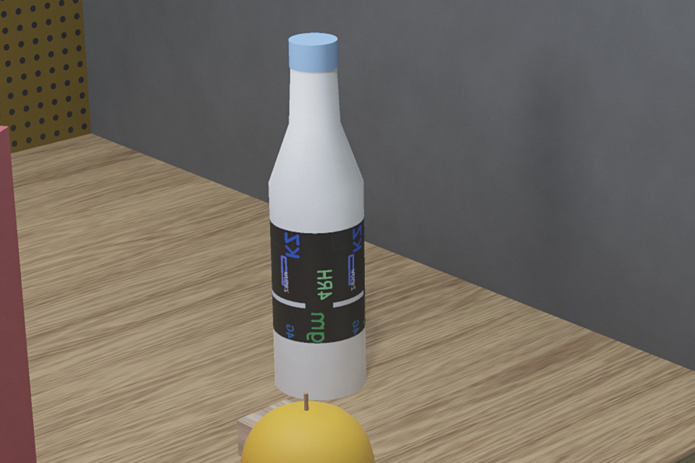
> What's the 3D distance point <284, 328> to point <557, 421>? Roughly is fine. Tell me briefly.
Around 7 in.
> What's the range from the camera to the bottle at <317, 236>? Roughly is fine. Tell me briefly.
Around 44 in.
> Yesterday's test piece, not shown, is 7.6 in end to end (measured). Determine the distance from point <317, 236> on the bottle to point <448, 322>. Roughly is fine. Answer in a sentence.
I'd say 7 in.
